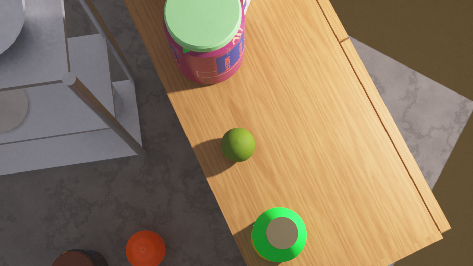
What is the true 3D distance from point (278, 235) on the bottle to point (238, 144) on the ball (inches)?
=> 5.8
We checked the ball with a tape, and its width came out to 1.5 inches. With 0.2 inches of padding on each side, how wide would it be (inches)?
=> 1.9
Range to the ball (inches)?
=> 26.6
